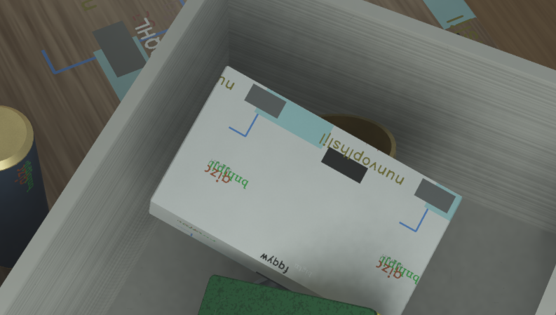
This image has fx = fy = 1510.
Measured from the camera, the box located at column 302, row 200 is 910 mm away.
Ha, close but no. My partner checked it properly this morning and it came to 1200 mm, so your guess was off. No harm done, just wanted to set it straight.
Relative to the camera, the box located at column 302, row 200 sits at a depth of 1200 mm.
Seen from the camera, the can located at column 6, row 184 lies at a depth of 1309 mm.
